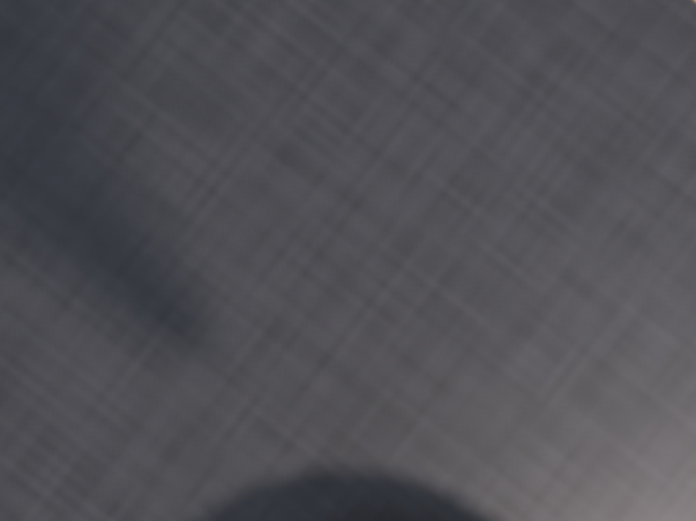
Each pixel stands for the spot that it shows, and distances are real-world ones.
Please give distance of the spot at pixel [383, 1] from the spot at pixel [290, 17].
24 mm
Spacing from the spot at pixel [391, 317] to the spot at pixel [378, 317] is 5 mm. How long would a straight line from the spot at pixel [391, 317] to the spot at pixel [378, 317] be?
5 mm
